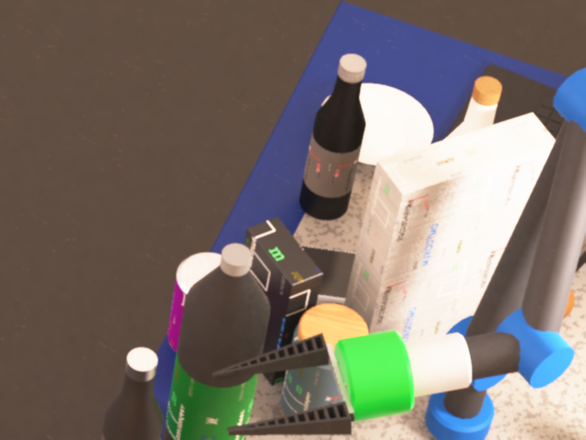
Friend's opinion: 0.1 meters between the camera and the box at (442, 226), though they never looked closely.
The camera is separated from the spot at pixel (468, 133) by 2.57 meters.
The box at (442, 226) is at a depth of 2.57 meters.
